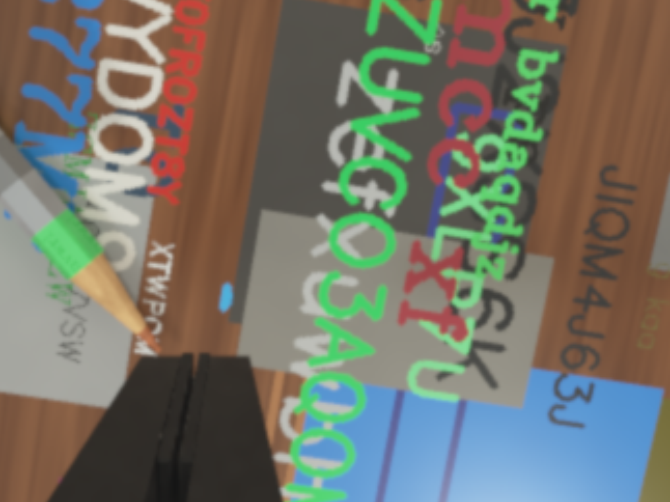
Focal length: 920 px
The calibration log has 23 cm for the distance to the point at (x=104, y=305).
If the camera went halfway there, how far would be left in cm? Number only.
11.5
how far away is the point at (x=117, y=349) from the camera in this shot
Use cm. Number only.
24.1
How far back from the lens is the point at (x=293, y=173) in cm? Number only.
23.8
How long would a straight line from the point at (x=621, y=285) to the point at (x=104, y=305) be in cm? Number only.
13.7
